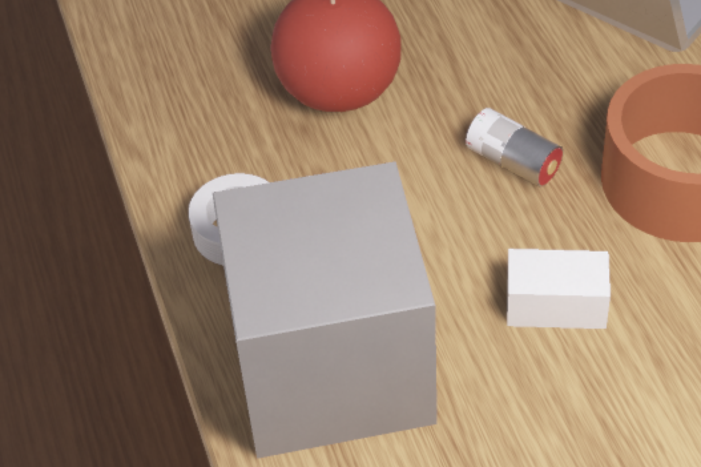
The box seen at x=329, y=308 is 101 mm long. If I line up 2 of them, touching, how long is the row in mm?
202 mm
